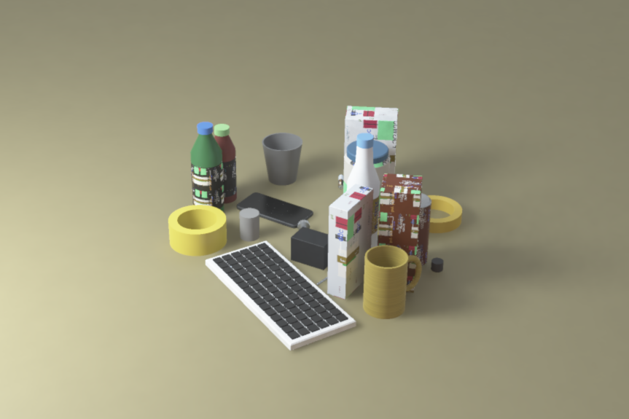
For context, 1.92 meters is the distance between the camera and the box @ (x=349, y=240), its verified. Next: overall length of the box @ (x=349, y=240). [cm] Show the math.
Distance = 192.0 cm (as stated)
Endpoints: (347, 297), (351, 187)
Size in pixels = √((351 - 347)² + (297 - 187)²) = 110 px
Focal length ≈ 1100 px
Physical size = distance · size in pixels / focal length = 192.0 · 110 / 1100 = 19.2 cm
